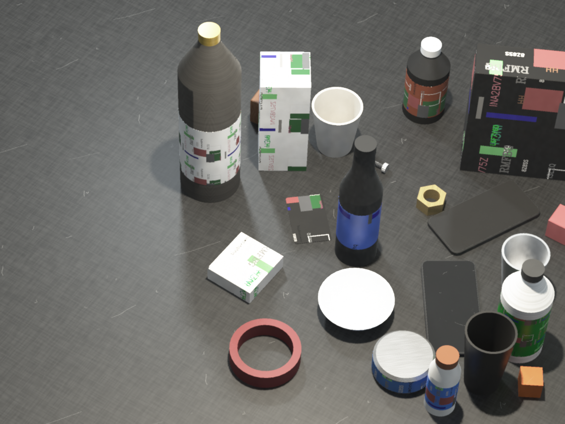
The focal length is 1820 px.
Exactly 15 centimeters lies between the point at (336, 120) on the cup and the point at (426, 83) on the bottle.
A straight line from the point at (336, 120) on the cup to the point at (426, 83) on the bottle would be 15 centimeters long.
